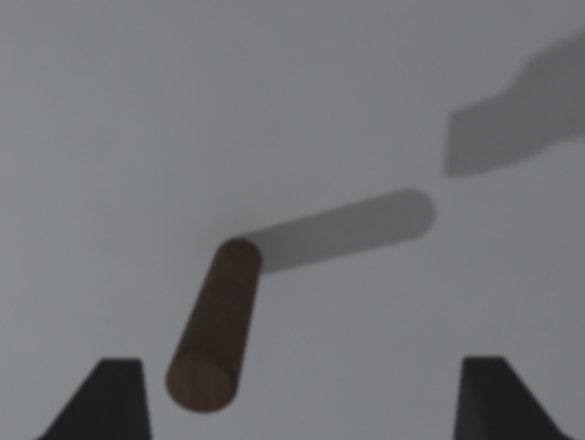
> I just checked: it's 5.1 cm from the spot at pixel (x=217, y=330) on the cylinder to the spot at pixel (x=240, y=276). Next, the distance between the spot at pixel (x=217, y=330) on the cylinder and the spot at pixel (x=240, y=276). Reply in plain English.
The 3D distance between the spot at pixel (x=217, y=330) on the cylinder and the spot at pixel (x=240, y=276) comes to 5.1 cm.
